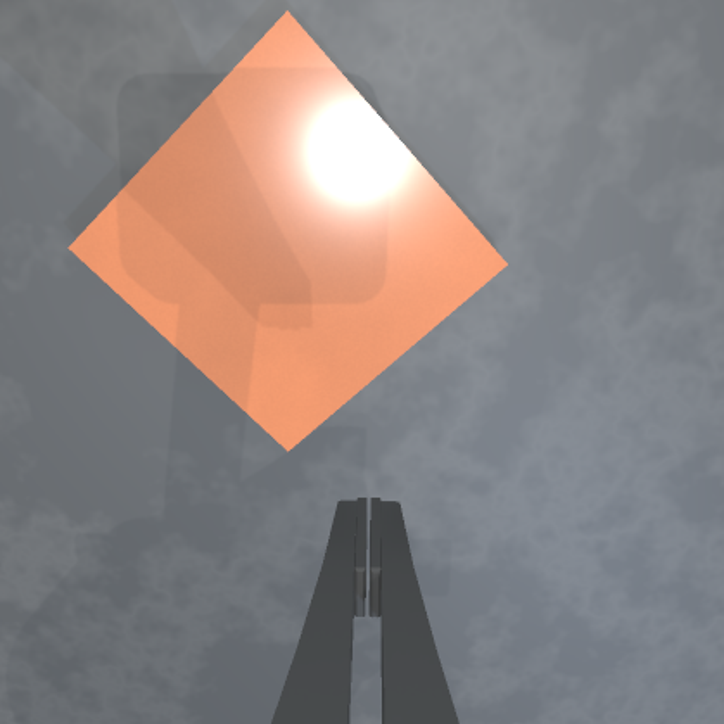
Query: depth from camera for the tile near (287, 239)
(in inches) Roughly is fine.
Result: 6 inches
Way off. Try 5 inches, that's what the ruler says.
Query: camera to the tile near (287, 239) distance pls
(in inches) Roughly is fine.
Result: 5 inches
